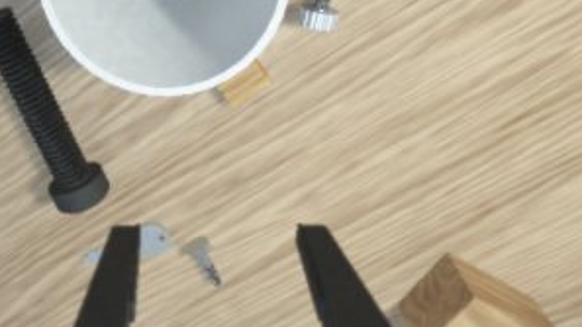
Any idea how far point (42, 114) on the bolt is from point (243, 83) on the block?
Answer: 10.1 centimetres.
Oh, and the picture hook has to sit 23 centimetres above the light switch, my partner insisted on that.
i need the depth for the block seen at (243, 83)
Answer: 32.6 centimetres.
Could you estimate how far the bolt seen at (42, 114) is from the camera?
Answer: 30.4 centimetres.
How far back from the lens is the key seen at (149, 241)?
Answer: 37.3 centimetres.
